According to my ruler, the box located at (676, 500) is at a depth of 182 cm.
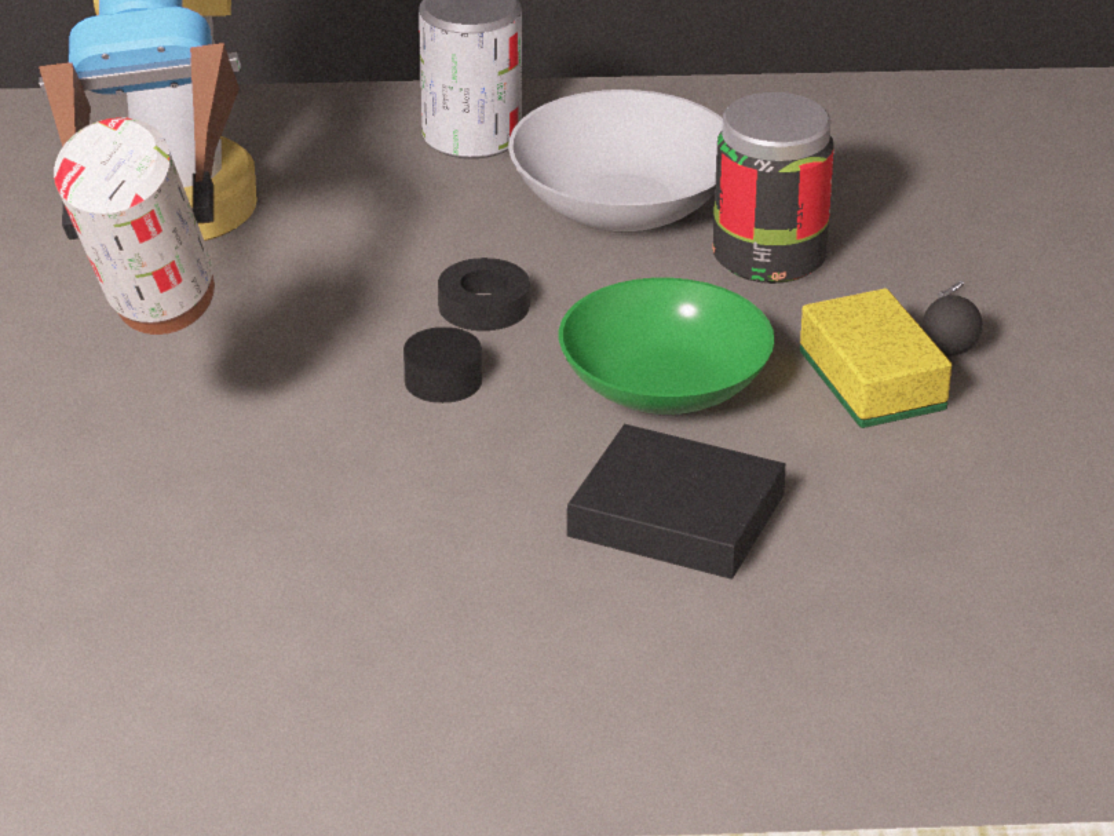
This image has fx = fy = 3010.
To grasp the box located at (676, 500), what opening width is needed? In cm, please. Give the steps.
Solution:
Depth = 182.0 cm (given)
Endpoints: (587, 476), (766, 523)
Size in the image = sqrt((766 - 587)^2 + (523 - 476)^2) = 185 px
Physical size = depth * size in the image / focal length = 182.0 * 185 / 3010 = 11.2 cm
